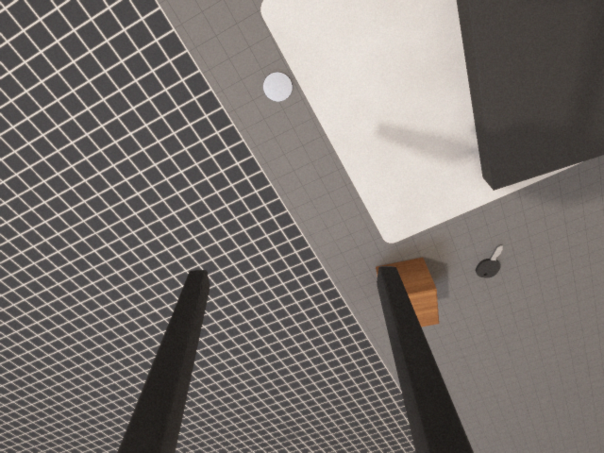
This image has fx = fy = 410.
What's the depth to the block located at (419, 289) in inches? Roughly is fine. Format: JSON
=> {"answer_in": 16}
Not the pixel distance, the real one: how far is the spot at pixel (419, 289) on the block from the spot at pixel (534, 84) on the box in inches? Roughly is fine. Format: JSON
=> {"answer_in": 8}
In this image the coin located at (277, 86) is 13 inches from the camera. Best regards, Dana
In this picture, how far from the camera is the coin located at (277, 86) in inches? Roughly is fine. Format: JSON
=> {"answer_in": 13}
